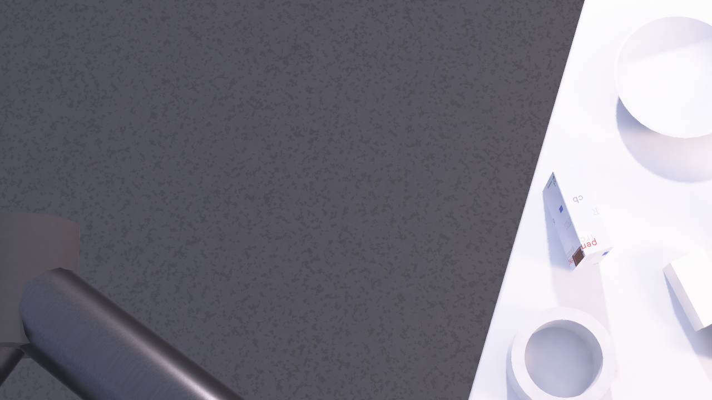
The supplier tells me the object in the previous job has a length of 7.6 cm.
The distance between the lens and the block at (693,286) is 110.5 cm.
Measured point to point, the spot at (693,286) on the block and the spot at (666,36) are 27.9 cm apart.
